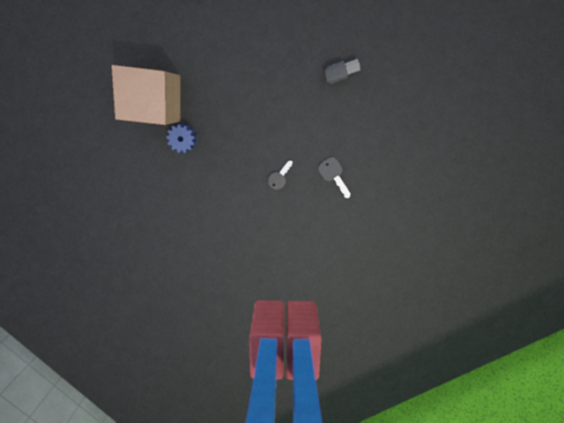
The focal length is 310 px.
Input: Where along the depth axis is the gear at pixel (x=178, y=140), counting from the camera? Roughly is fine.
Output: about 36 centimeters
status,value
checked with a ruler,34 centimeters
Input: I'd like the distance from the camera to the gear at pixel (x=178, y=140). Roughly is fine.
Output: 34 centimeters
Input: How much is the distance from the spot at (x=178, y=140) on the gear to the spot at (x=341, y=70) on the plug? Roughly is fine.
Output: about 19 centimeters
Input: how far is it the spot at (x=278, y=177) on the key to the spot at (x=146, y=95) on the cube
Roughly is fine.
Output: about 16 centimeters
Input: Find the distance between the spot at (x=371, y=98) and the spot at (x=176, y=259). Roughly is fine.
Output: about 31 centimeters
